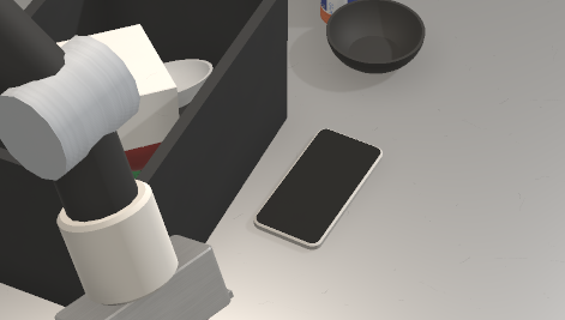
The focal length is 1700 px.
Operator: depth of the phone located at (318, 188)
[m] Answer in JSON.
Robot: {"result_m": 1.59}
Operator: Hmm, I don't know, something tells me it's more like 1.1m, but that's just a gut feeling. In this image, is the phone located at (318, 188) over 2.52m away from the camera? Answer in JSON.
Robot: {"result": false}
